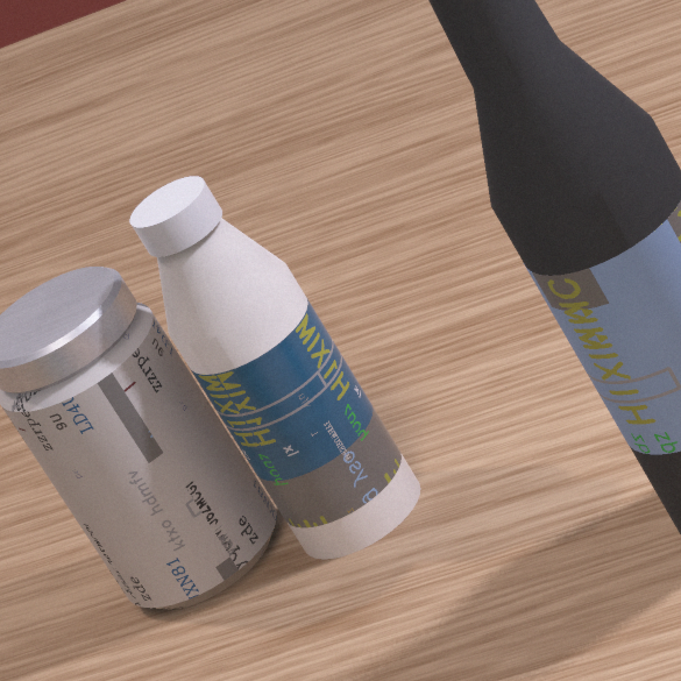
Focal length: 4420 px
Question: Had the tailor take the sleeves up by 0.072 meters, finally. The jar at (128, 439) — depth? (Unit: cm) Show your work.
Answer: True span: about 6.3 cm
Endpoints: (55, 486), (202, 392)
Span in the image = sqrt((202 - 55)^2 + (486 - 392)^2) = 174 px
Depth = focal length * true span / span in the image = 4420 * 6.3 / 174 = 160.0 cm
